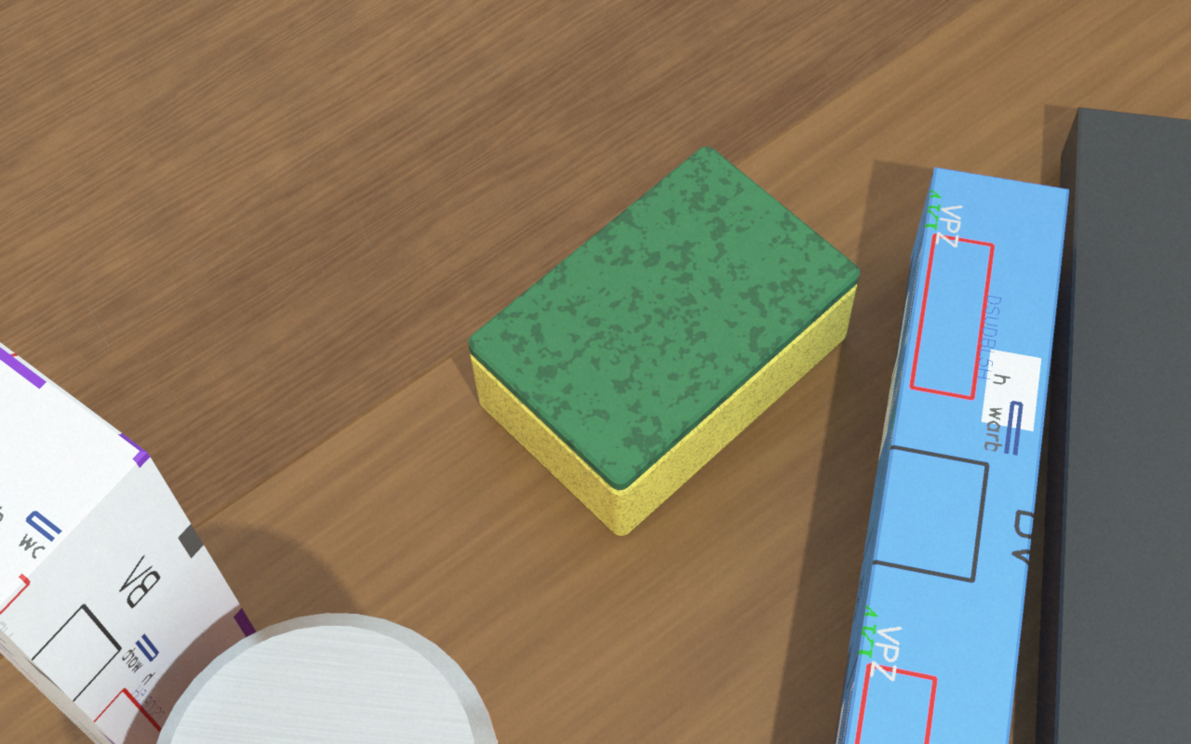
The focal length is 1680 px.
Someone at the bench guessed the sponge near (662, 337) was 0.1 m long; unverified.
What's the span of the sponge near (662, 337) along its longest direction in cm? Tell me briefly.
It's 9.8 cm long.
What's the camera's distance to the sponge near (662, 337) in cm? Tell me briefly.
Somewhere near 44.7 cm.
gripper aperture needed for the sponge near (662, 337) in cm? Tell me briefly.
About 6.8 cm across.
